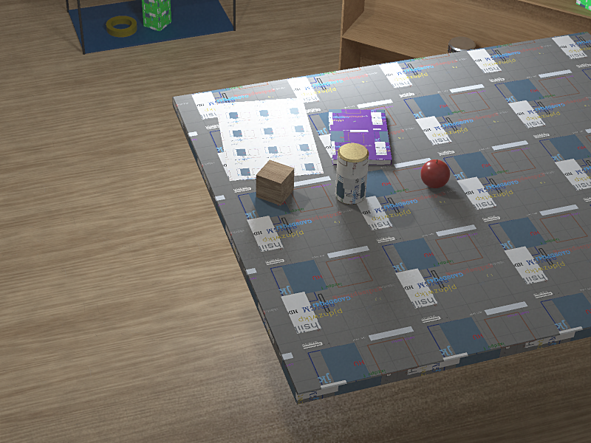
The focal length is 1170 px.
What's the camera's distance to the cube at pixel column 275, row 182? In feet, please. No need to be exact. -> 8 ft
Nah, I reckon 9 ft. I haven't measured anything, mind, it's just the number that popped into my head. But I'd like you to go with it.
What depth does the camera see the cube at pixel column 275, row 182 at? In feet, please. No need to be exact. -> 8 ft
